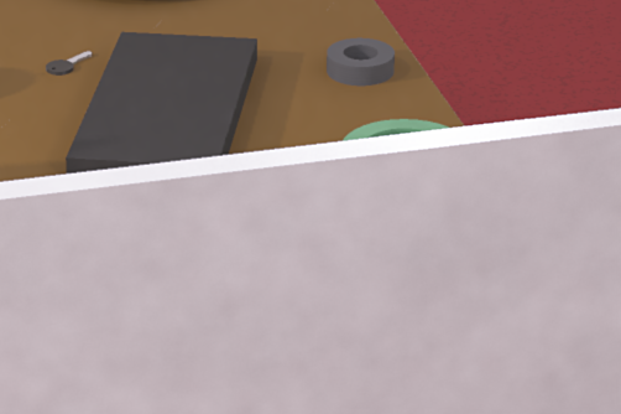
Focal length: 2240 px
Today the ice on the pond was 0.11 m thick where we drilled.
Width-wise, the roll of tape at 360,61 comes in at 0.06 m.
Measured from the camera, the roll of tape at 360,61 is 2.02 m away.
